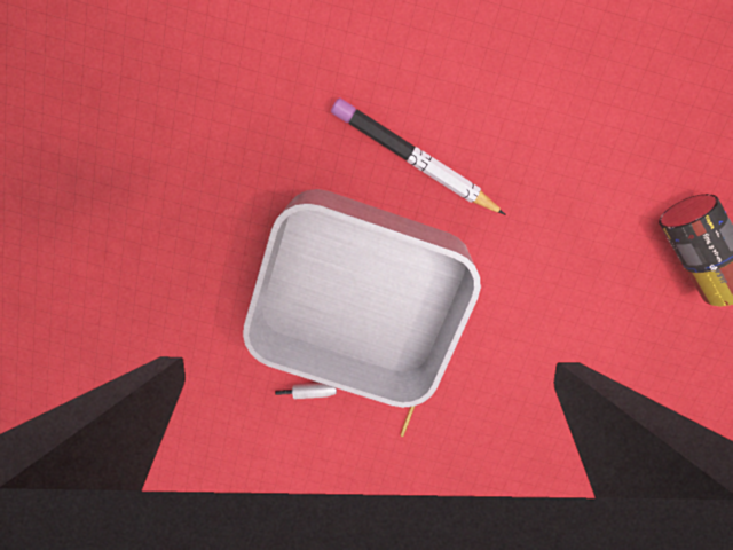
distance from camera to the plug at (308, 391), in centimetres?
38 centimeters
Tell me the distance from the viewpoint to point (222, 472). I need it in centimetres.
42.1 centimeters
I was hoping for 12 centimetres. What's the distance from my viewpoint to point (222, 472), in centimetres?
42.1 centimeters
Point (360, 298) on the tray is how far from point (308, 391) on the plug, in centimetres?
7.8 centimeters
